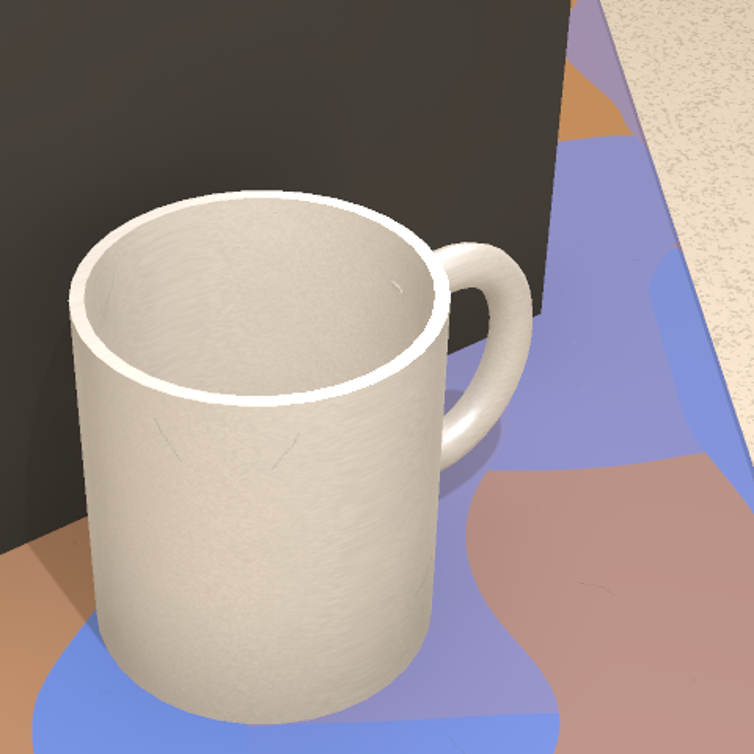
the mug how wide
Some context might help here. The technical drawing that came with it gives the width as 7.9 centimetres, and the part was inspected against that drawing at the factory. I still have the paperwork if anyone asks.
7.9 centimetres
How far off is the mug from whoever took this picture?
about 35.6 centimetres
